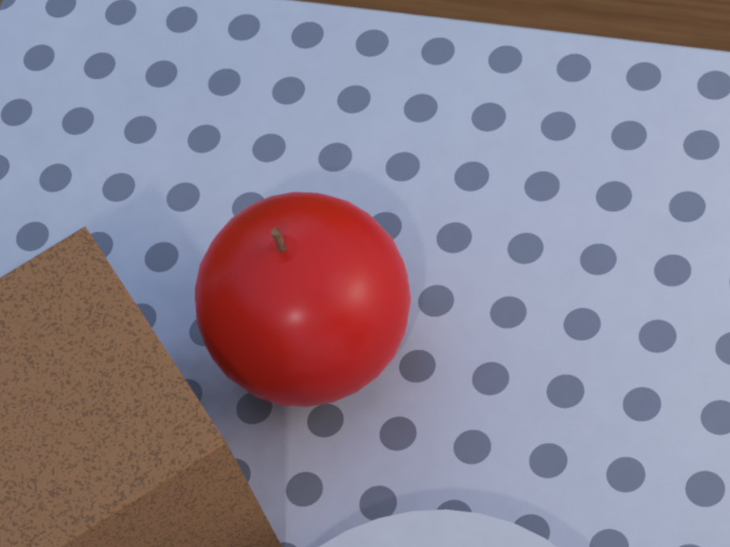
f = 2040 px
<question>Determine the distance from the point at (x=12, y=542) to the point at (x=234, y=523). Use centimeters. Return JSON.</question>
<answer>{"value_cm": 7}</answer>
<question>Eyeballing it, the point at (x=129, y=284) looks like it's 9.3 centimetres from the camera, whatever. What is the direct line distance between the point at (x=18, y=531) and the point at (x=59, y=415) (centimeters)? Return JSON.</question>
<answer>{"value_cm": 3.5}</answer>
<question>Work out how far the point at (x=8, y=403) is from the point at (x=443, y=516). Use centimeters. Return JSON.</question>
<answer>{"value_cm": 12.9}</answer>
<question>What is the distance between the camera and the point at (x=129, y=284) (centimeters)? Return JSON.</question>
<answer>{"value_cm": 67.7}</answer>
